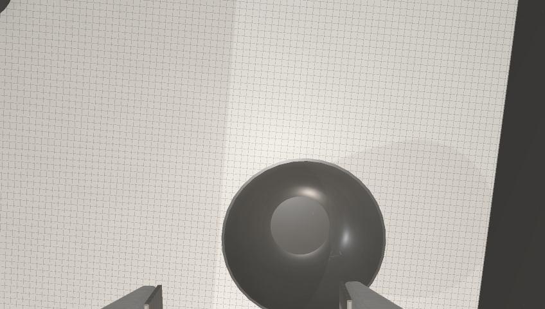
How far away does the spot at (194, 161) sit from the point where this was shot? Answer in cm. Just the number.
50.2
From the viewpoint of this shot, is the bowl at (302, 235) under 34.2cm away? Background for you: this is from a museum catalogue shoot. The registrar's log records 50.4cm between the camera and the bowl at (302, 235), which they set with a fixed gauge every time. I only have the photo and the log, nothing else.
nope
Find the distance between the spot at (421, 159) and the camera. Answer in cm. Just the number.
49.9
